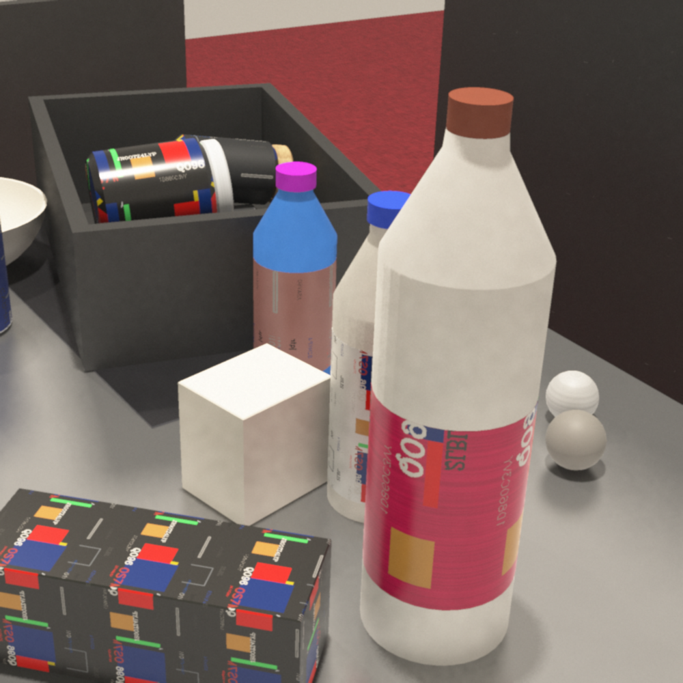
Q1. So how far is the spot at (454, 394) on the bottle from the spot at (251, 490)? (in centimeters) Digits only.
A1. 22

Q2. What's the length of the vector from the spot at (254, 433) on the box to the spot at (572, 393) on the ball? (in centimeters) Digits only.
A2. 26.3

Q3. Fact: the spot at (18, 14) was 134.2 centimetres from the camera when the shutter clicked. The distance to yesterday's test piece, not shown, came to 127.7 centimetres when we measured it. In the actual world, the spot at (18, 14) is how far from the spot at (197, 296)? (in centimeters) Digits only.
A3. 62.7

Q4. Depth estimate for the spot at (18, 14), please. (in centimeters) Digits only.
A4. 134.2

